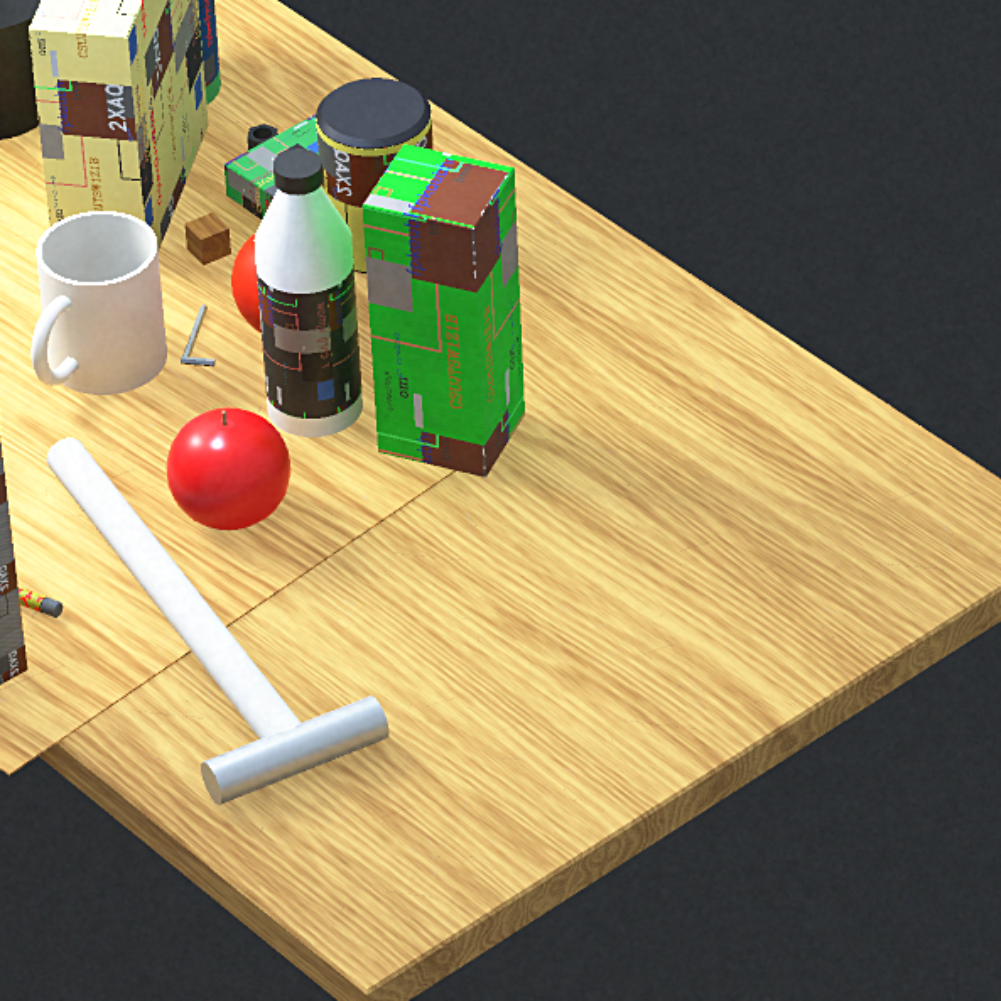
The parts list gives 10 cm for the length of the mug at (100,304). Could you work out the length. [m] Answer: 0.1 metres.
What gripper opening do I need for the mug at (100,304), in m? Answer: 0.07 metres.
